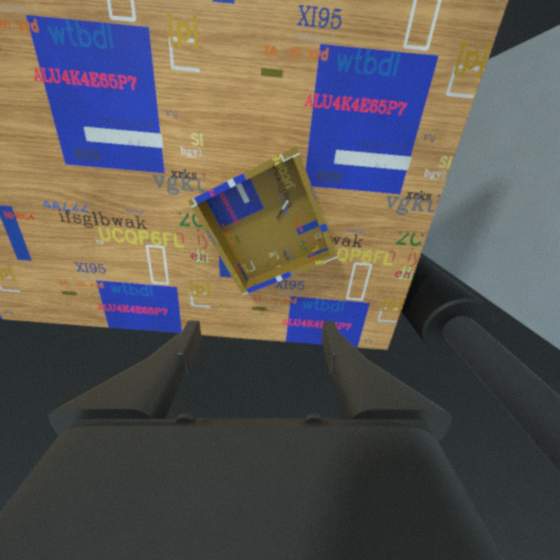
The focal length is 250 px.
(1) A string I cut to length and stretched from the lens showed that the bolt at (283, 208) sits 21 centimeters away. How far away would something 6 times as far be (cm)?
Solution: 126 centimeters.
